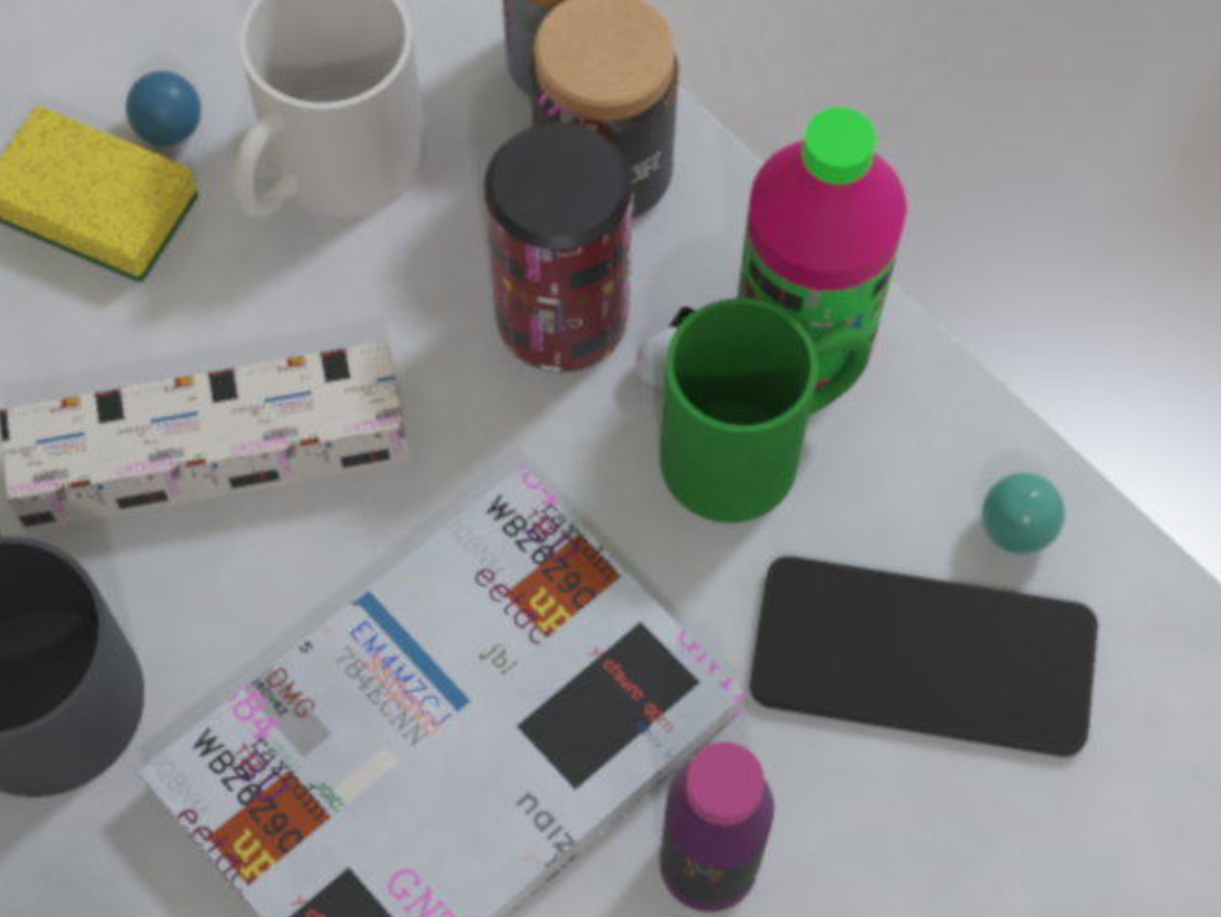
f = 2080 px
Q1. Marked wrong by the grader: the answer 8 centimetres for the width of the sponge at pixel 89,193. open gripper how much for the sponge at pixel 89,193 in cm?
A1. 6.3 cm

